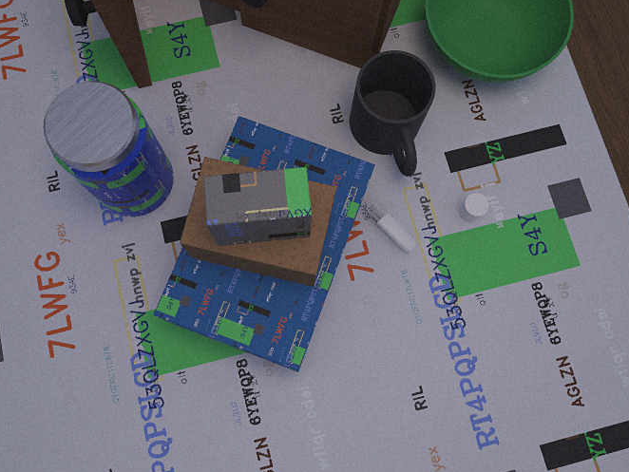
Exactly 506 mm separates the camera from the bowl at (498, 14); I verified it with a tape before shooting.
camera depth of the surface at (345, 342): 449 mm
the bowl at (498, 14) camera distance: 506 mm
